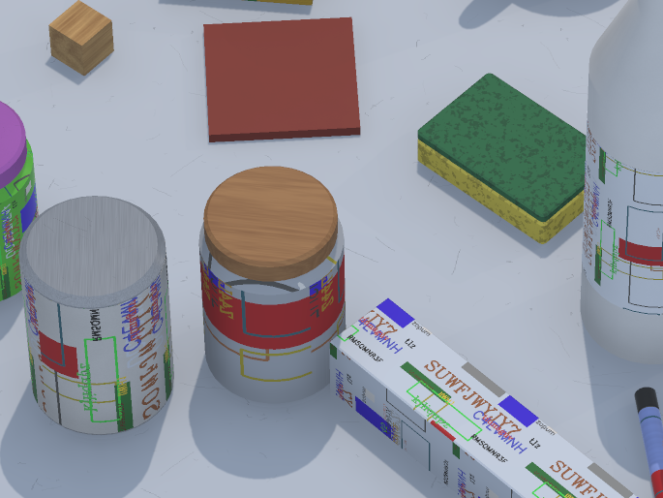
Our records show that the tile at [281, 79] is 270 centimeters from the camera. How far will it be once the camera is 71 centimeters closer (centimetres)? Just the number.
199

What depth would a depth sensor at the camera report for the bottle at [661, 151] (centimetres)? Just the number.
244

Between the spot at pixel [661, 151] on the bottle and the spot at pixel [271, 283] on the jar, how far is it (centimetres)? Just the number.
21

